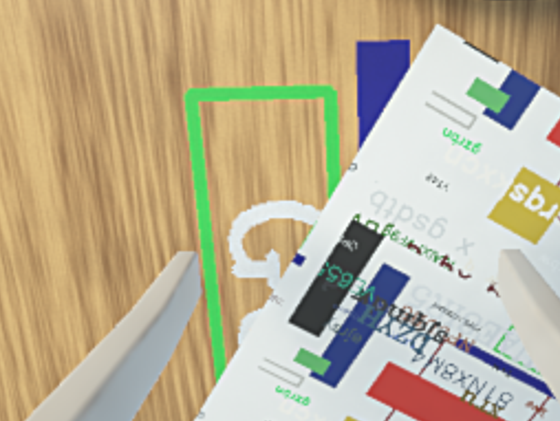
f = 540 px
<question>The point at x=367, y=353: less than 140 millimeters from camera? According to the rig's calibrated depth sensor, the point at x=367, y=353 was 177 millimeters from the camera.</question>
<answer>No.</answer>
